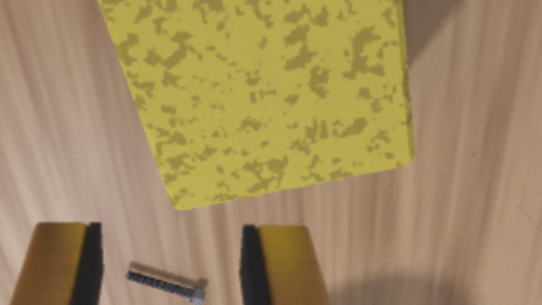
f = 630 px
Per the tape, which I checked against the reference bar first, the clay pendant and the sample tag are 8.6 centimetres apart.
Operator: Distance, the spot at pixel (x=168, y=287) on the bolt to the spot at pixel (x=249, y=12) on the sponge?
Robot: 12.7 centimetres
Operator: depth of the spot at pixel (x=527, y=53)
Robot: 20.4 centimetres
